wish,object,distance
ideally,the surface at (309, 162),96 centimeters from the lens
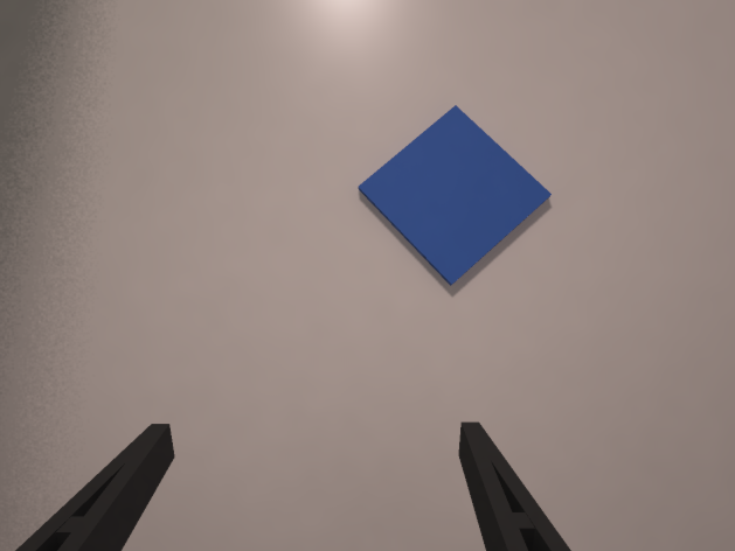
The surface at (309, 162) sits 18.9 centimeters from the camera.
